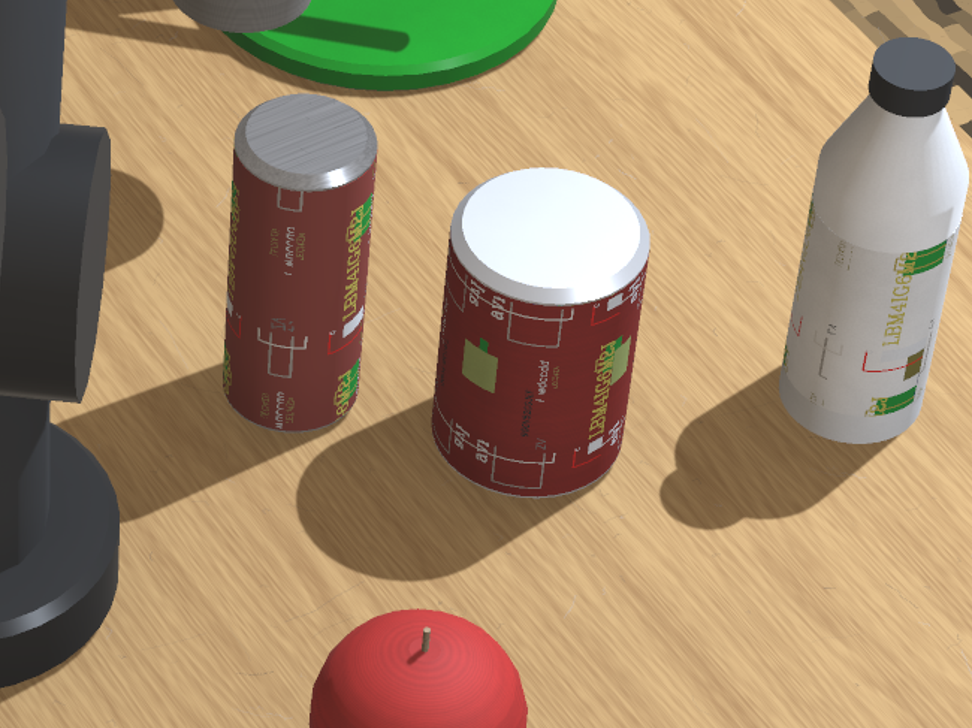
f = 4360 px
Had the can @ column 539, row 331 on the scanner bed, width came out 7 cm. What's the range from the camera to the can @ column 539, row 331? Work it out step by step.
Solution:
Real size ≈ 7.0 cm, as given
Opposite edges: (441, 319), (634, 346)
Apparent size = √((634 − 441)² + (346 − 319)²) = 195 px
Distance = focal length × real size / apparent size = 4360 × 7.0 / 195 = 156.5 cm
